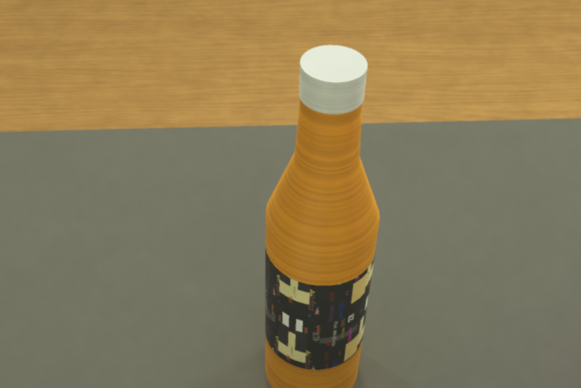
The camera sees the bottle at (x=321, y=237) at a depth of 374mm.
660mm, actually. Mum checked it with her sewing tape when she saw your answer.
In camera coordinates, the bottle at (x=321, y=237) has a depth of 660mm.
